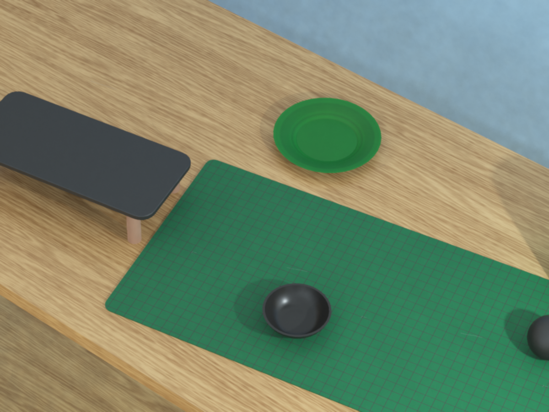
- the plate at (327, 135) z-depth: 2.2m.
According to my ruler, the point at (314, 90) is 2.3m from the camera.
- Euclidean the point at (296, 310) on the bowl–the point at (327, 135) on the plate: 0.3m.
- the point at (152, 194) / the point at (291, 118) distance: 0.3m.
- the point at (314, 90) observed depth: 2.3m.
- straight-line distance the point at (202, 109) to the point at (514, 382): 0.6m.
